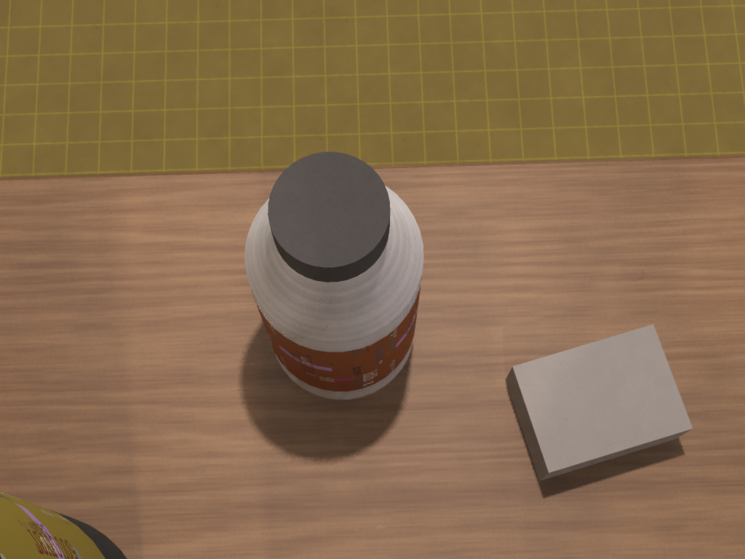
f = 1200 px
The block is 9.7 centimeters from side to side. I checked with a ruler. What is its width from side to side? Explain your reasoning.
True size = 9.7 cm (your figure)
No estimate is needed, so the answer is 9.7 cm.
